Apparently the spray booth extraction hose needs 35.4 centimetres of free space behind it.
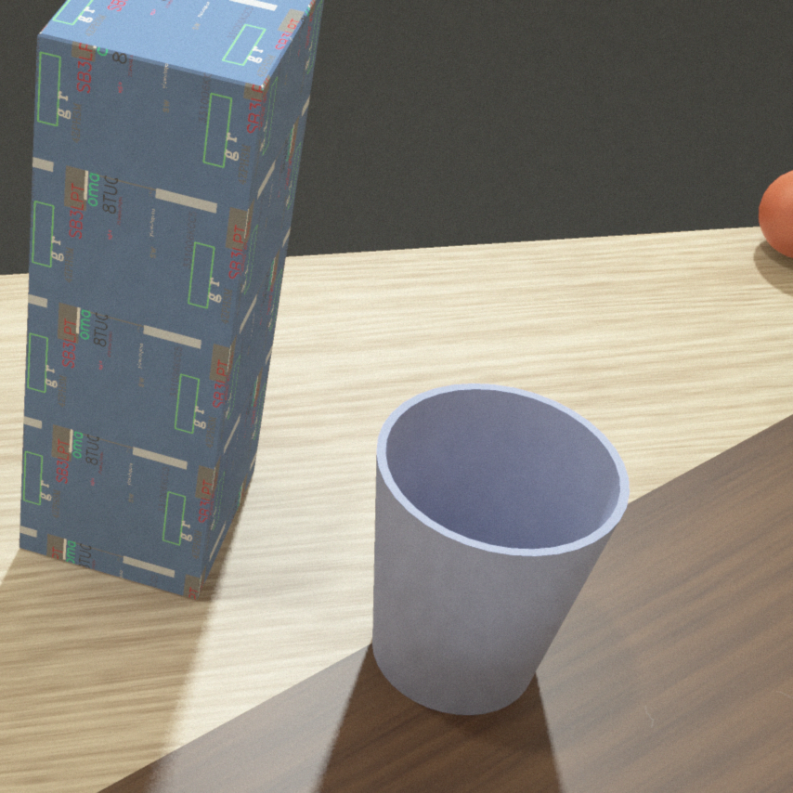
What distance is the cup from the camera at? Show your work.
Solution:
Actual size ≈ 7.4 cm
Opposite edges: (375, 490), (574, 600)
Size in the image = √((574 - 375)² + (600 - 490)²) = 227 px
Focal length ≈ 1810 px
Depth = focal length · actual size / size in the image = 1810 · 7.4 / 227 = 59.0 cm
